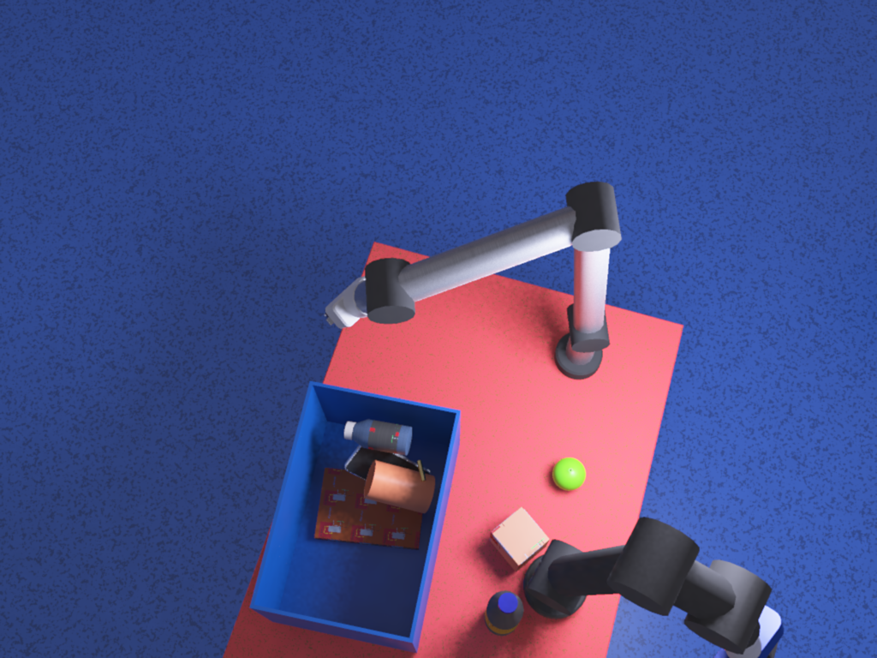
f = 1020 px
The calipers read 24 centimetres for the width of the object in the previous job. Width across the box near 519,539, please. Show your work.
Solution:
Distance ≈ 176.8 cm
Edge pixels: (501, 553), (536, 523)
Span in the image = √((536 − 501)² + (553 − 523)²) = 46 px
Physical span = distance × span in the image / focal length = 176.8 × 46 / 1020 = 8.0 cm
